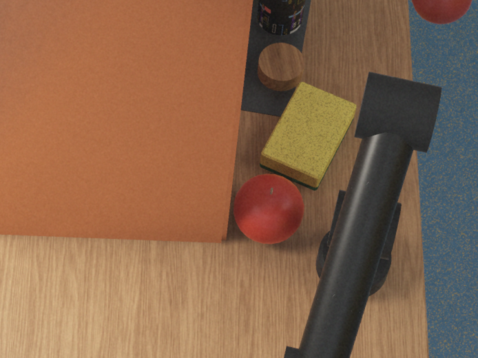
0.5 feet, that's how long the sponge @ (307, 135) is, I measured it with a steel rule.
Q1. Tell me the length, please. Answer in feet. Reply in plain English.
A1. According to the information above, 0.5 feet.

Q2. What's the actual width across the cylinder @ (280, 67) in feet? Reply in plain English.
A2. 0.2 feet

